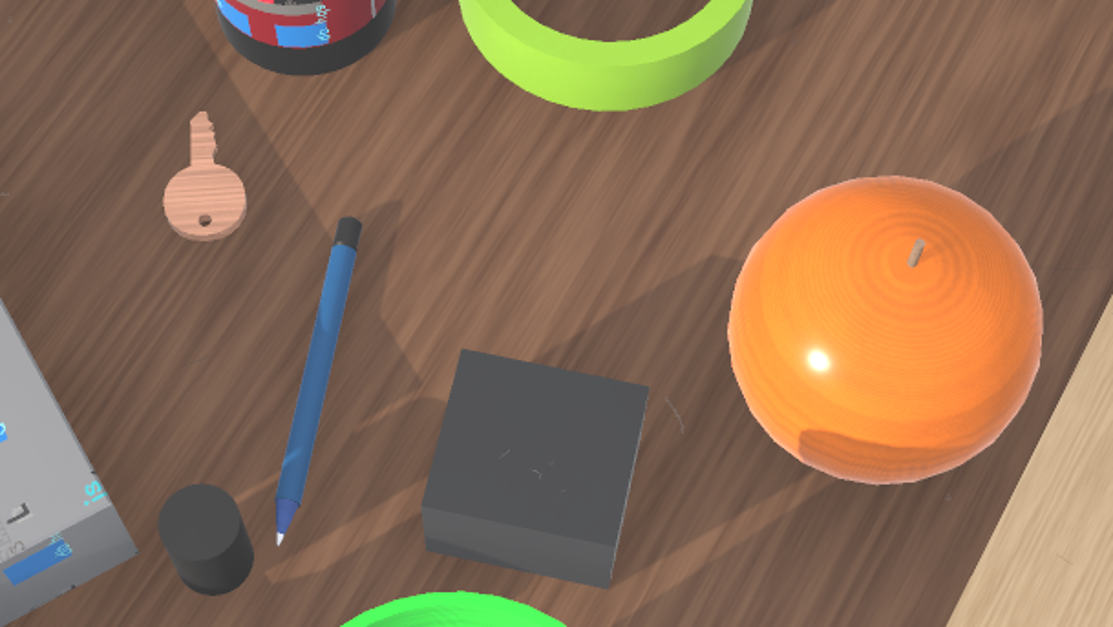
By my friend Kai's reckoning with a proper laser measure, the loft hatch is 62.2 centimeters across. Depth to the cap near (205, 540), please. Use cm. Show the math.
Real size ≈ 2.1 cm
Opposite edges: (170, 558), (242, 522)
Size in pixels = √((242 − 170)² + (558 − 522)²) = 80 px
Focal length ≈ 1860 px
Depth = focal length × real size / size in pixels = 1860 × 2.1 / 80 = 48.8 cm
